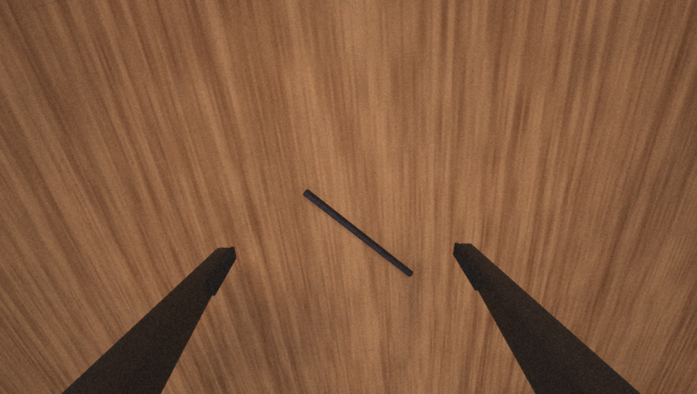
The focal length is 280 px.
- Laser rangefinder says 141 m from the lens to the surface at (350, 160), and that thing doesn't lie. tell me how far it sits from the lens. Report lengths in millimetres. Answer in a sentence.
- 141 m can't be right. It looks like about 141 mm.
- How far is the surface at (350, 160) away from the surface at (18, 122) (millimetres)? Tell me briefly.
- Around 155 mm, point to point.
